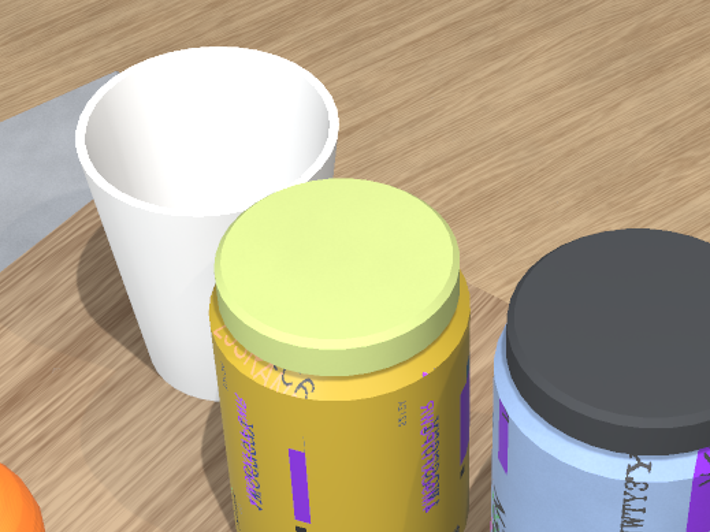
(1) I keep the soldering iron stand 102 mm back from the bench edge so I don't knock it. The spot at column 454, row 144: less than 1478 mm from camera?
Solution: no
